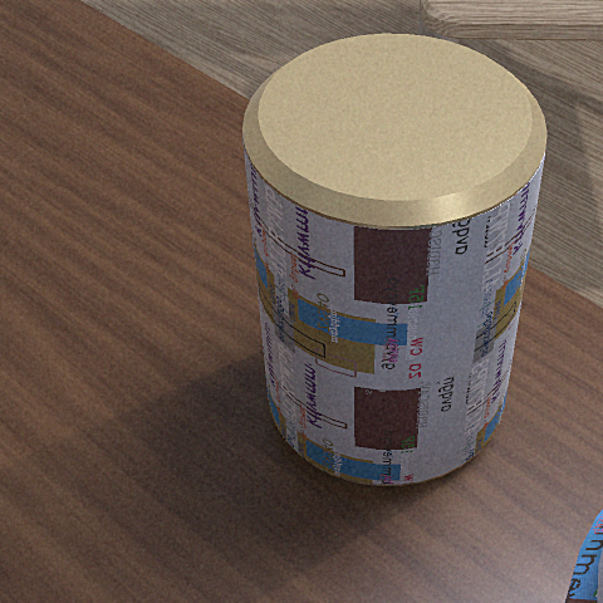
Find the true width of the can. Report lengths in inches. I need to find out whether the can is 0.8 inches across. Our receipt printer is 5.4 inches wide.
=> 2.8
